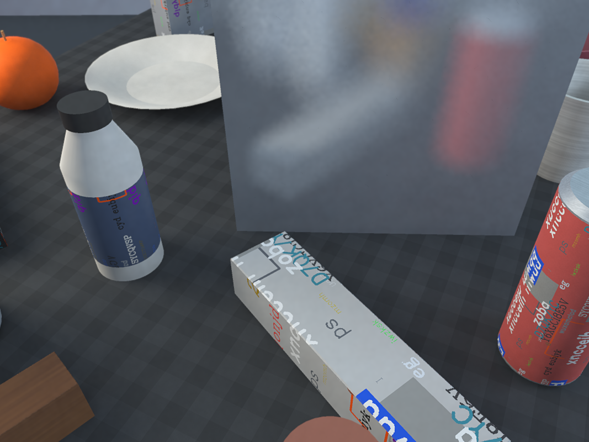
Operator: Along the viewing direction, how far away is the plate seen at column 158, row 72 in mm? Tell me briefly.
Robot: The depth of the plate seen at column 158, row 72 is 645 millimeters.
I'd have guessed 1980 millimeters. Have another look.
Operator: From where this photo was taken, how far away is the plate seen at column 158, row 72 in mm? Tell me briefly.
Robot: The plate seen at column 158, row 72 has a depth from the camera of 645 millimeters.
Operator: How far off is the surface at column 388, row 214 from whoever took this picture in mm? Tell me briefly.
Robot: The z-distance from the camera to the surface at column 388, row 214 is 416 millimeters.
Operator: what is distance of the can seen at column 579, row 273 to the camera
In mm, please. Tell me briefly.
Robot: The can seen at column 579, row 273 has a depth from the camera of 260 millimeters.
